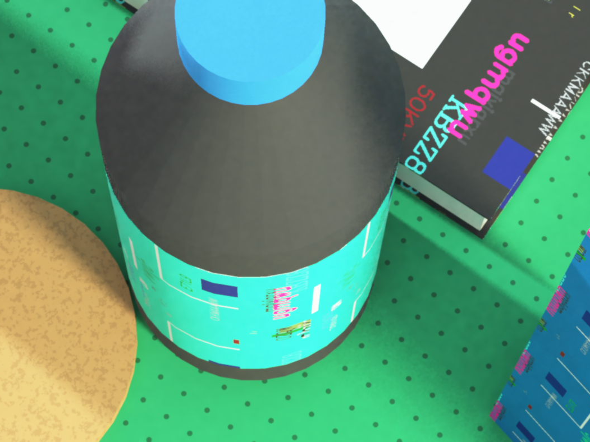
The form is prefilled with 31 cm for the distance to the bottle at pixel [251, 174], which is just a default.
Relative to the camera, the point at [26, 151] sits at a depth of 59 cm.
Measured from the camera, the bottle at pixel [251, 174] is 44 cm away.
